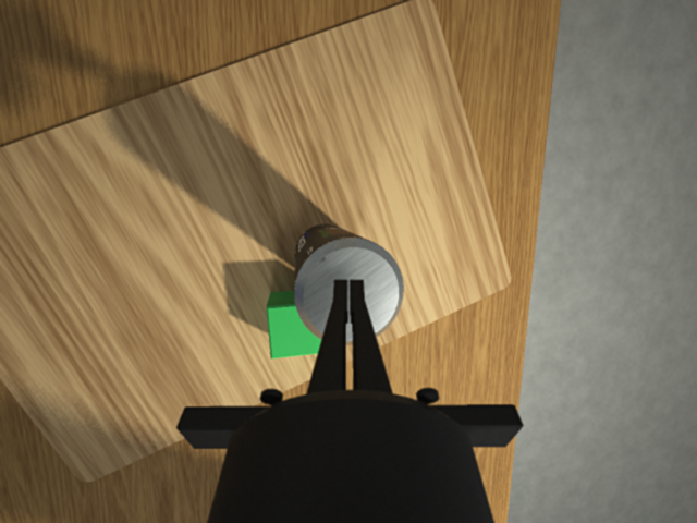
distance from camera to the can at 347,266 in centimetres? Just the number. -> 13.7
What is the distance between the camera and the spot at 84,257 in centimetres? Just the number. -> 23.8
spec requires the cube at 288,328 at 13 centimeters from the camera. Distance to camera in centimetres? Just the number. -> 23.2
